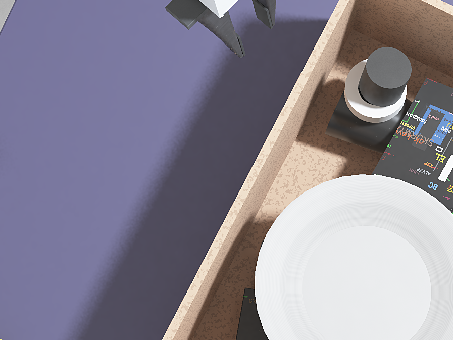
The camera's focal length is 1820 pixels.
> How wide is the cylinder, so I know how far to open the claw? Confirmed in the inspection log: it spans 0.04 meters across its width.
0.04 meters.
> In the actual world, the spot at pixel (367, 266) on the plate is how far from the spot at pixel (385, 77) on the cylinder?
Around 0.17 meters.
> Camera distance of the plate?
Around 1.58 meters.
